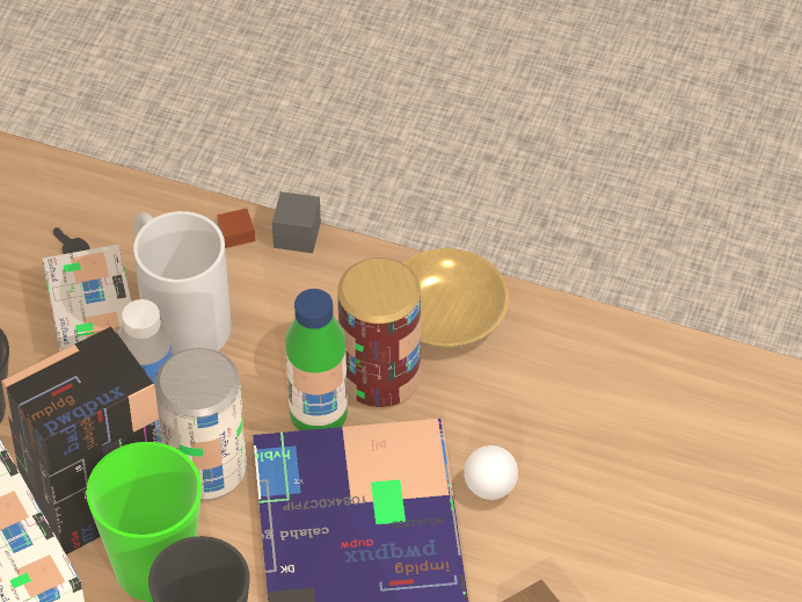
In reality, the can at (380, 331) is 0.06 metres wide.
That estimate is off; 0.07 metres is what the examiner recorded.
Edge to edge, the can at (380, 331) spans 0.07 metres.
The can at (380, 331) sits 2.61 metres from the camera.
